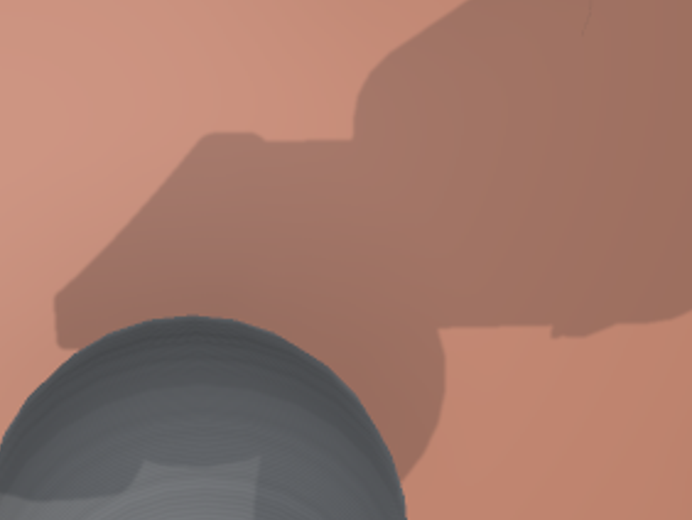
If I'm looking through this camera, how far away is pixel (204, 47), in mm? ~166 mm
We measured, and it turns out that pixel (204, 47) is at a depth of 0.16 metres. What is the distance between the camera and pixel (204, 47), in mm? 160 mm
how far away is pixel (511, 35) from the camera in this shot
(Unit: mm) ~173 mm
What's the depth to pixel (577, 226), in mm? ~187 mm
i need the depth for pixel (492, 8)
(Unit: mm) ~170 mm
